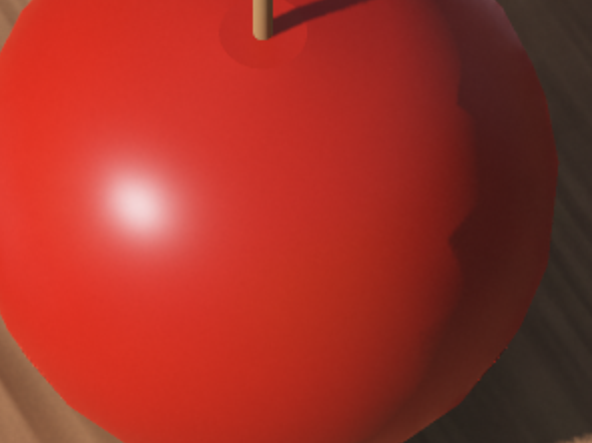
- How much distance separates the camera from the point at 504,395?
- ~68.8cm
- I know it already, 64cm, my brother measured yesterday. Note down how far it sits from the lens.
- 64cm
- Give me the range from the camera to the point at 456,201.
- ~59.1cm
